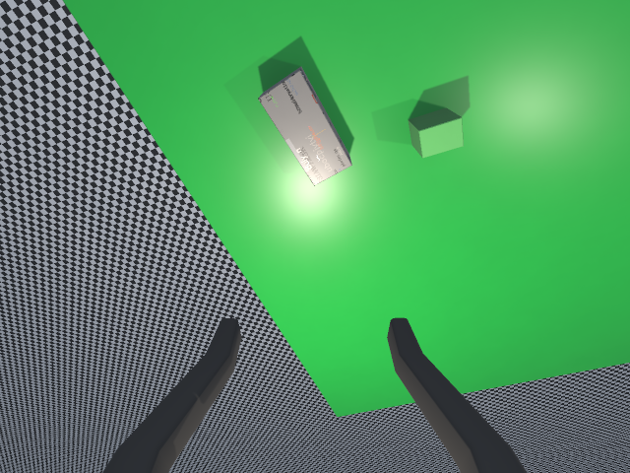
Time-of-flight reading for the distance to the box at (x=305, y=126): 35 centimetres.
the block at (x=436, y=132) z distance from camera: 34.1 centimetres
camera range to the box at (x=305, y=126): 35 centimetres
